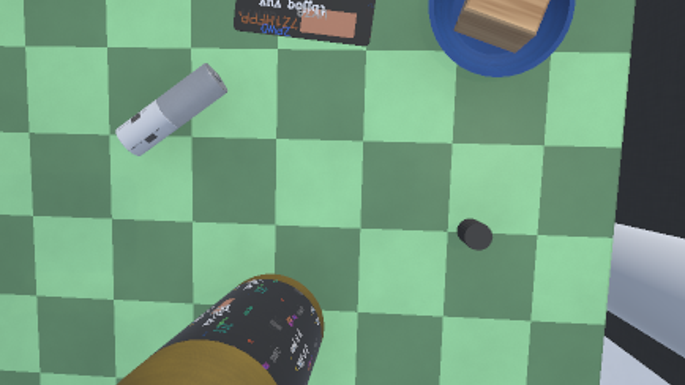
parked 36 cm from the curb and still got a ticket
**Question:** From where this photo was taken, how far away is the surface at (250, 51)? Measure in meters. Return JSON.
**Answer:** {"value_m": 0.299}

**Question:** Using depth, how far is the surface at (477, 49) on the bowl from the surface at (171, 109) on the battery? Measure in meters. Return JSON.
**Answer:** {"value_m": 0.187}

